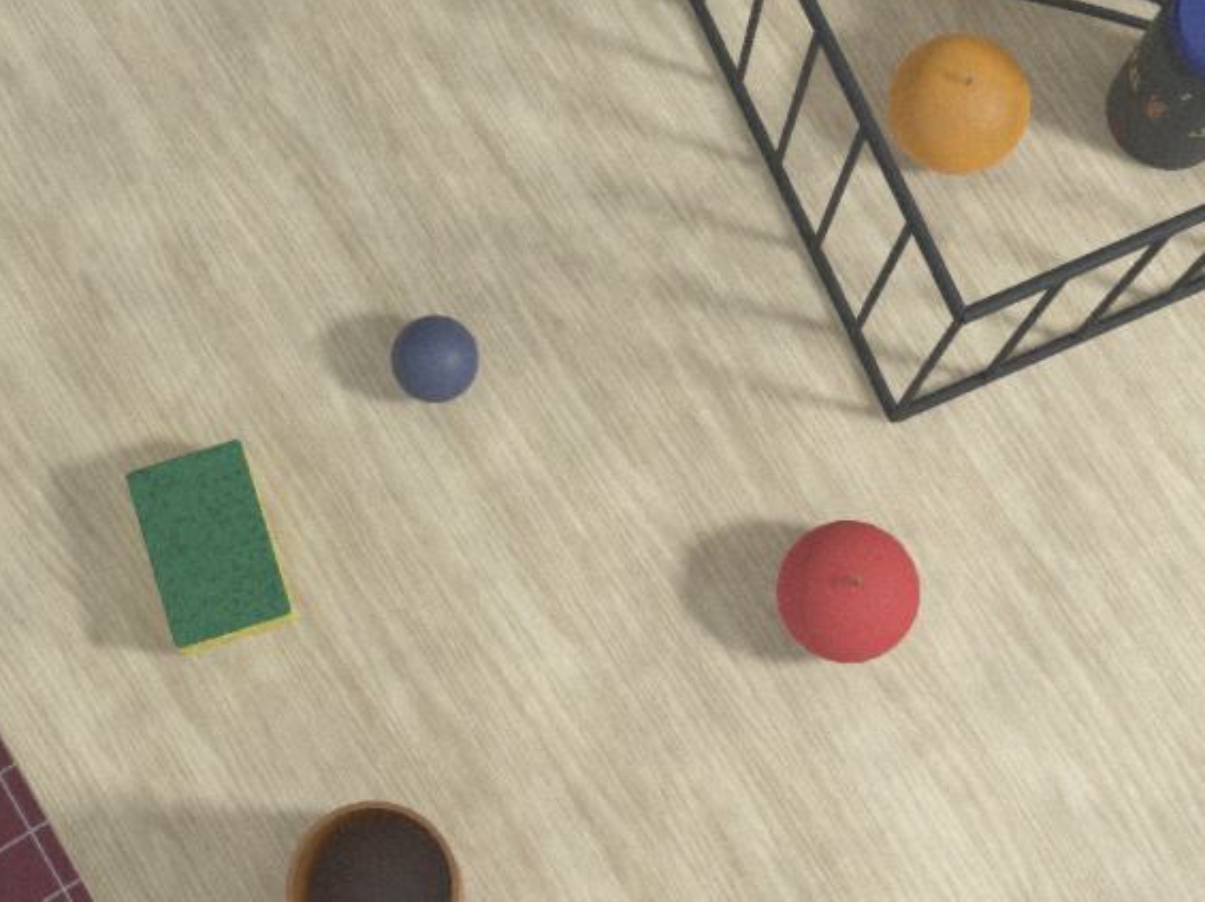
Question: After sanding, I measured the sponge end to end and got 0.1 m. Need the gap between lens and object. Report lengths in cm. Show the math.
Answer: True size = 10.0 cm (from the question)
Opposite edges: (183, 457), (238, 639)
Size in the image = sqrt((238 - 183)**2 + (639 - 457)**2) = 190 px
Focal length ~ 2700 px
Depth = focal length * true size / size in the image = 2700 * 10.0 / 190 = 142.1 cm
